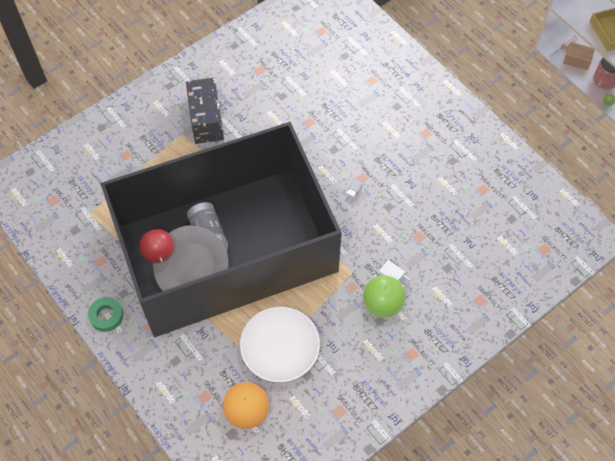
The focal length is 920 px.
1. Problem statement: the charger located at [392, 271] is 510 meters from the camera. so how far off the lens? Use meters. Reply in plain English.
510 meters can't be right. It looks like about 1.8 meters.
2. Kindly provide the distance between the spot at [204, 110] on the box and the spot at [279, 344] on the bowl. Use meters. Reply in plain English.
That's roughly 0.52 meters.
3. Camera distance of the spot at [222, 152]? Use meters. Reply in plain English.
Somewhere near 1.77 meters.
